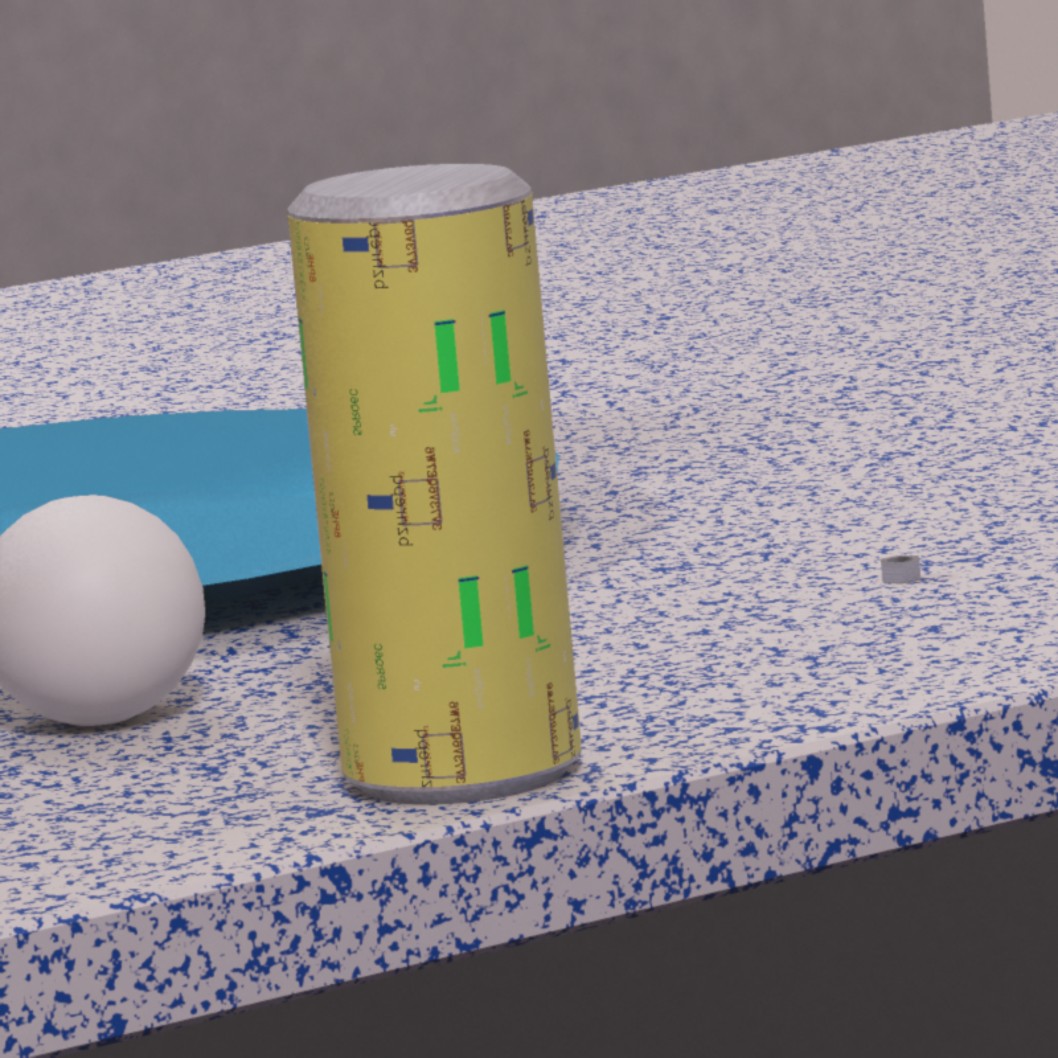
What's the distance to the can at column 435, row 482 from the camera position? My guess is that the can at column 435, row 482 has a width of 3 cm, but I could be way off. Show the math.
Physical size ≈ 5.2 cm
Edges: (315, 495), (556, 473)
Apparent size = √((556 − 315)² + (495 − 473)²) = 242 px
Focal length ≈ 6040 px
Distance = focal length × physical size / apparent size = 6040 × 5.2 / 242 = 129.8 cm
